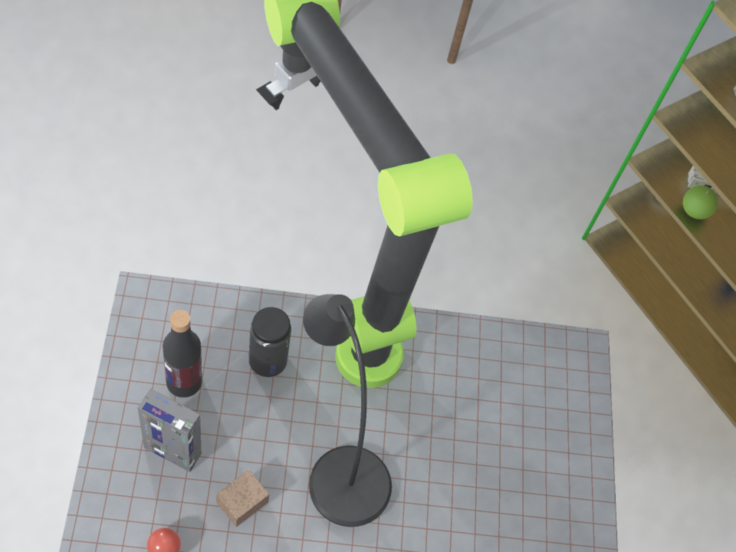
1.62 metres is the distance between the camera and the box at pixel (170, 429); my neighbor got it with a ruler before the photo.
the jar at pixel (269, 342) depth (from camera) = 1.73 metres.
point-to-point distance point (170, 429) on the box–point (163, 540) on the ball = 0.17 metres.
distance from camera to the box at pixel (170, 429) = 1.62 metres.
